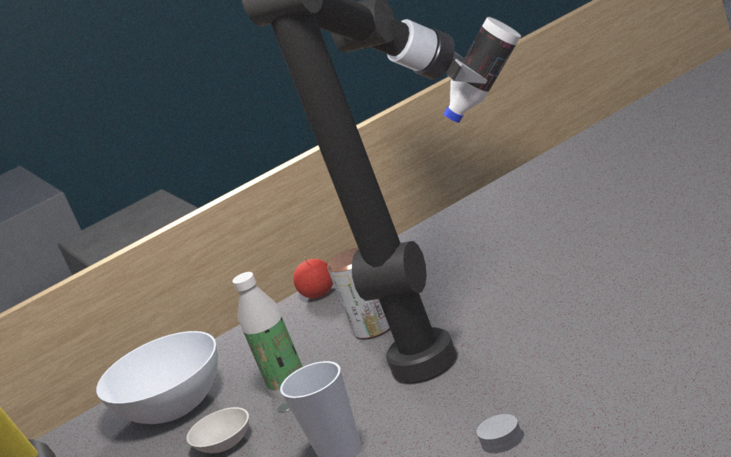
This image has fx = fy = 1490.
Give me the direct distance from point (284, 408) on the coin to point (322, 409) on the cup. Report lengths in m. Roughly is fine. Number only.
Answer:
0.2
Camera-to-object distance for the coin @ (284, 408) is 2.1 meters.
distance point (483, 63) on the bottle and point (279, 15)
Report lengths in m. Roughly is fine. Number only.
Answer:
0.6
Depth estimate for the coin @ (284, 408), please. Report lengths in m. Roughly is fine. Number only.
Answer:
2.1
